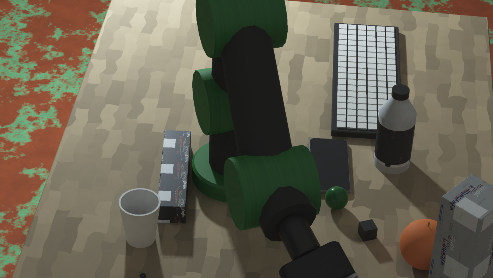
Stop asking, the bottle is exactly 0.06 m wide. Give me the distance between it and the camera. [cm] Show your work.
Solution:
Actual size = 6.0 cm (from the question)
Opposite edges: (377, 126), (414, 131)
Size in pixels = √((414 - 377)² + (131 - 126)²) = 37 px
Focal length ≈ 1270 px
Distance from the camera = focal length × actual size / size in pixels = 1270 × 6.0 / 37 = 205.9 cm
